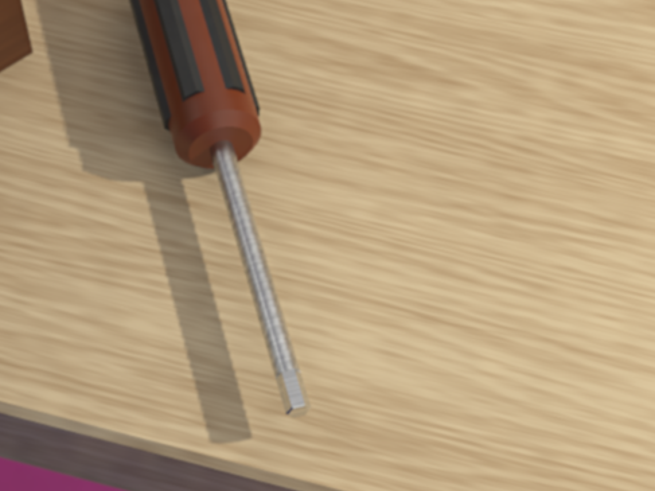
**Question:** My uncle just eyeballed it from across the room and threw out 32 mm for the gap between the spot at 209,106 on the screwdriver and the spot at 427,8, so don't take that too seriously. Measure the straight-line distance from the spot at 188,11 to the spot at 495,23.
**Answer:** 88 mm

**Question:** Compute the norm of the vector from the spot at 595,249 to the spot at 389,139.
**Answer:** 63 mm

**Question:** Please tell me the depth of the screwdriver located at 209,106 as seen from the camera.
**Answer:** 436 mm

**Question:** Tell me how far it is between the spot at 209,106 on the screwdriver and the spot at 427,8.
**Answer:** 83 mm

